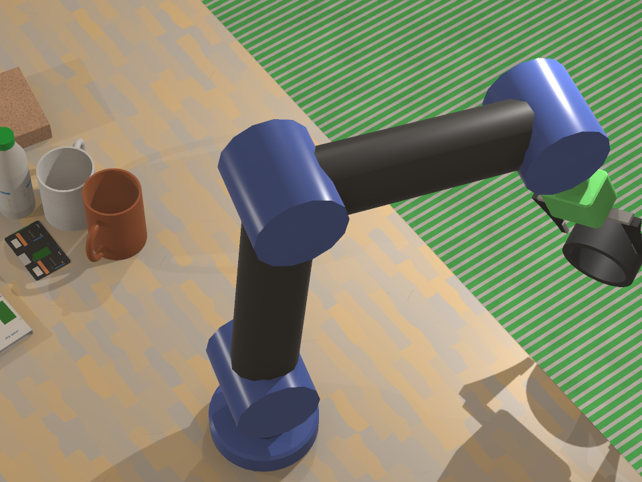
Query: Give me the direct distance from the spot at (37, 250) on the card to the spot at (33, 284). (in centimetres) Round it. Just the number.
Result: 5
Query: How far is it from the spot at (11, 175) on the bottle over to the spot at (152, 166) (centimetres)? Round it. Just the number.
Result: 22
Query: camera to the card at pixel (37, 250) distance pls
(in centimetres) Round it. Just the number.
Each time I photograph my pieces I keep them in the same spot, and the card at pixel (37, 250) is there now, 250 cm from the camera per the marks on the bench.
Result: 250
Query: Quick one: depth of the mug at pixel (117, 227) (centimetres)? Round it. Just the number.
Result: 243
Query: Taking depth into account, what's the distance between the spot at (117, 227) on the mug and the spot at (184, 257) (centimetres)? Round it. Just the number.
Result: 12
